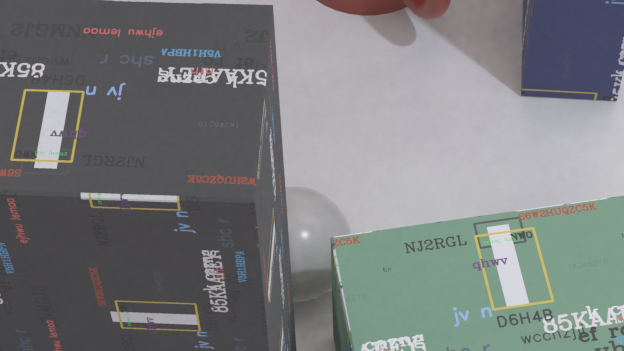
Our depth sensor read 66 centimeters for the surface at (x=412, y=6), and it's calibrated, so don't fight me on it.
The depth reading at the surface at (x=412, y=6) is 66 centimeters.
